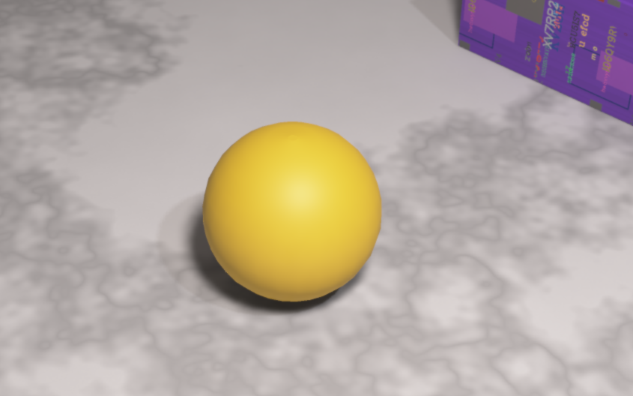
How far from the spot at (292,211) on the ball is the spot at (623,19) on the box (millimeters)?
I'd say 201 millimeters.
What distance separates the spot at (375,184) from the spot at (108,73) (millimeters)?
approx 194 millimeters
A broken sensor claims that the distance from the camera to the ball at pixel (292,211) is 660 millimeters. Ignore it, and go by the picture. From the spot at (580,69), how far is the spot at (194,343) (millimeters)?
Approximately 233 millimeters.
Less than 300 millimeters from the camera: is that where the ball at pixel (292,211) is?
no
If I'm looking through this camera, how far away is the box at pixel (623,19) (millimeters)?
It's about 574 millimeters away.
